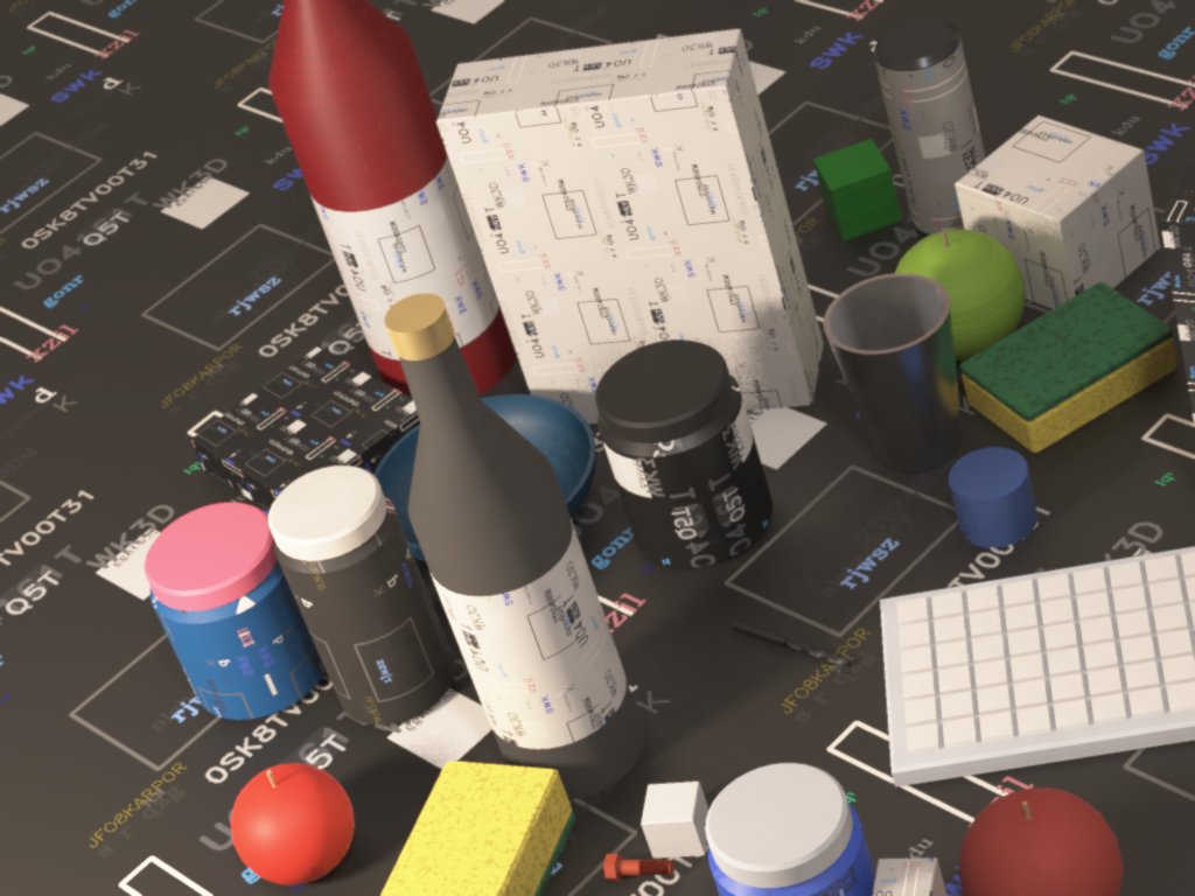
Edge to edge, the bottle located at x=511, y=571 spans 0.07 meters.
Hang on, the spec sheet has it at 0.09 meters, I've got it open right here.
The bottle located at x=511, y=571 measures 0.09 meters across.
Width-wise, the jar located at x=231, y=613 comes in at 0.09 meters.
